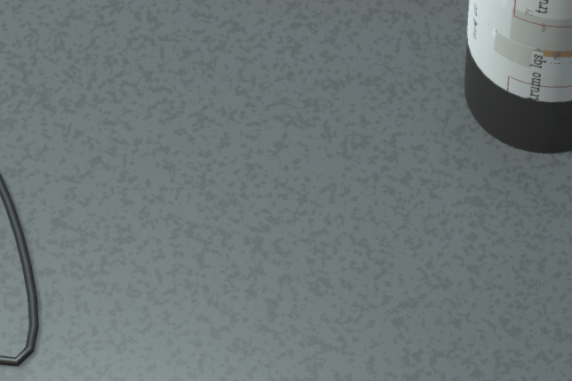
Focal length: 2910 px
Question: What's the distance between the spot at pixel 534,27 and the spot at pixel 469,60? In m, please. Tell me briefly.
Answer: That's roughly 0.07 m.

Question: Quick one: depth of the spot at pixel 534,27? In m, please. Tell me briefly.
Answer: It's 1.27 m away.

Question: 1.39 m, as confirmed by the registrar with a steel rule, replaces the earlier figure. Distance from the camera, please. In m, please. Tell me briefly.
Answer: The camera is 1.39 m from the spot at pixel 534,27.

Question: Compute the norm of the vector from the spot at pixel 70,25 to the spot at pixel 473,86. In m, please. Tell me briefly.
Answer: It comes to 0.22 m.

